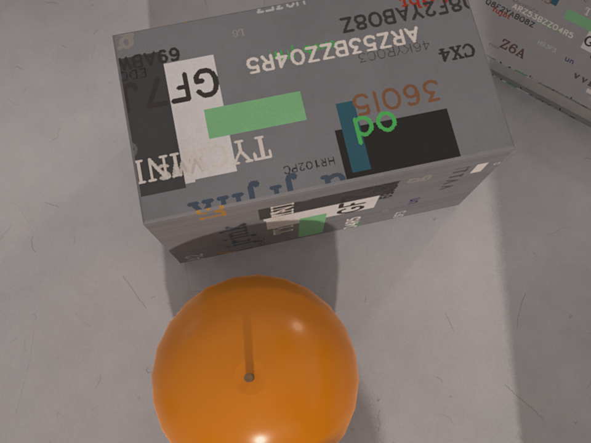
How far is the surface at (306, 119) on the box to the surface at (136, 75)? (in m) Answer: 0.057 meters
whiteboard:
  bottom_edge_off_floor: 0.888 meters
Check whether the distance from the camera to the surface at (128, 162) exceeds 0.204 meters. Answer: yes
